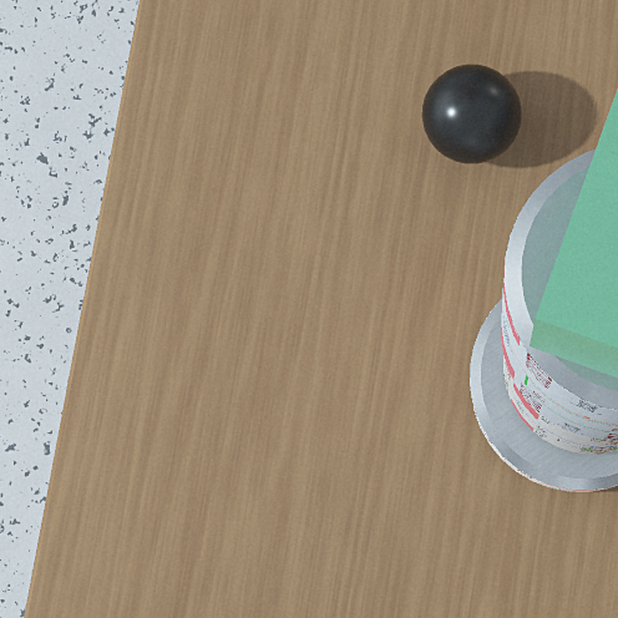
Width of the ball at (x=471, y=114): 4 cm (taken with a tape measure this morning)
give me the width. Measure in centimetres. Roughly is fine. 4 cm
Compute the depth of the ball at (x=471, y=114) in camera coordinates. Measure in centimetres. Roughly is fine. 71 cm.
